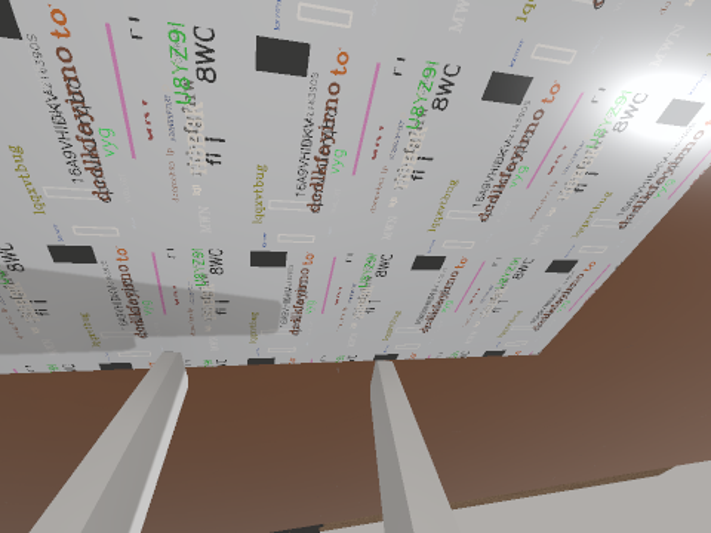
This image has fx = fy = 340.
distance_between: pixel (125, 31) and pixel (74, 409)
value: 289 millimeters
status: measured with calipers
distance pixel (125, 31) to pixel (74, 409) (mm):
289
